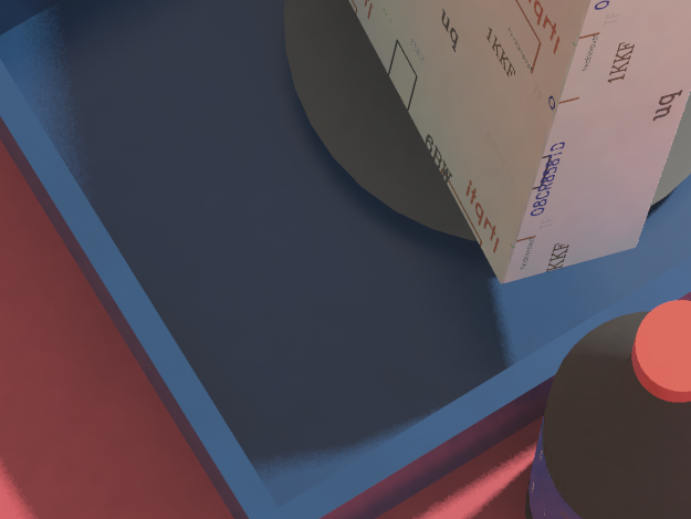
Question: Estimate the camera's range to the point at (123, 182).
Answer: I'd say 1.56 meters.

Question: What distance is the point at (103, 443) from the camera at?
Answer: The point at (103, 443) sits about 1.54 meters away.

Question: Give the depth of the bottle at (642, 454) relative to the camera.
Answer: I'd estimate 1.31 meters.

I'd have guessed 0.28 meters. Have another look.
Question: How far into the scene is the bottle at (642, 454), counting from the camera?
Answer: It's 1.31 meters away.

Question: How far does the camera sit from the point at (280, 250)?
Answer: Close to 1.55 meters.

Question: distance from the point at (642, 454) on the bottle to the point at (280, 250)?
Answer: Approximately 0.28 meters.

